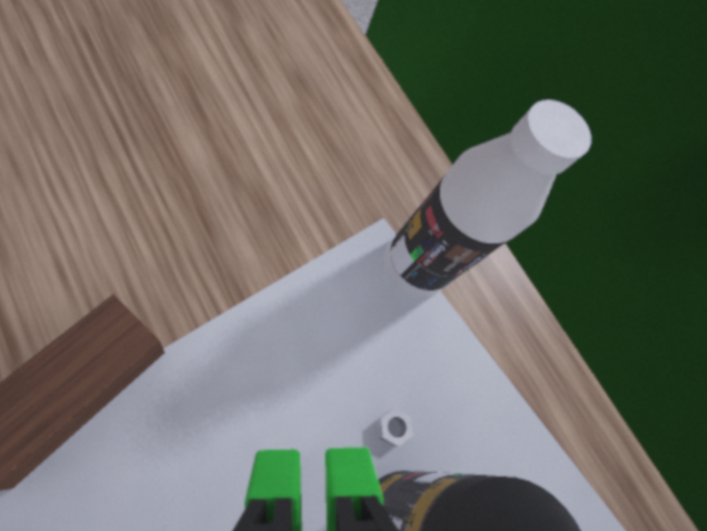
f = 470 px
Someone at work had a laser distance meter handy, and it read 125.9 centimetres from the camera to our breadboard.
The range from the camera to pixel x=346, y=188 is 36 centimetres.
